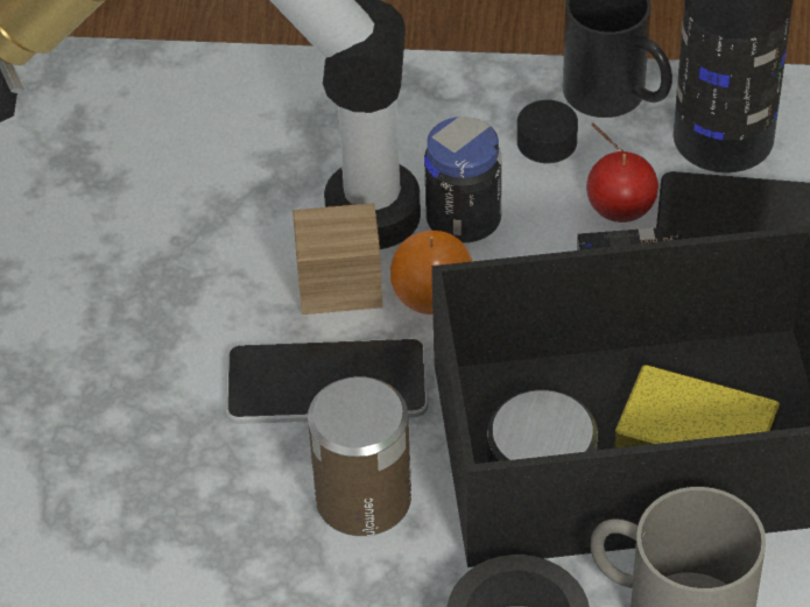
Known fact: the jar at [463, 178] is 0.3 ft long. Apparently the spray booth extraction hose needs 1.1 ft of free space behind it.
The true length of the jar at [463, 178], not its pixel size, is 0.3 ft.
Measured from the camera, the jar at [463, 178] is 5.6 ft away.
